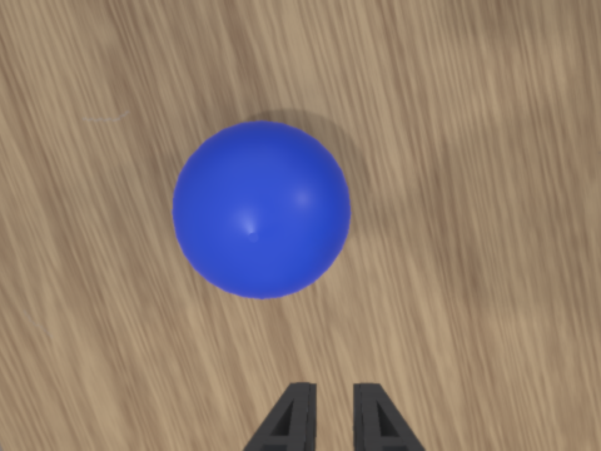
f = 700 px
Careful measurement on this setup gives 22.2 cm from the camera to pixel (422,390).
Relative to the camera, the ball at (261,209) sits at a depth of 15.9 cm.
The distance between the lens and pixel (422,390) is 22.2 cm.
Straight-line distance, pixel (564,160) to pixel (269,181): 9.2 cm.
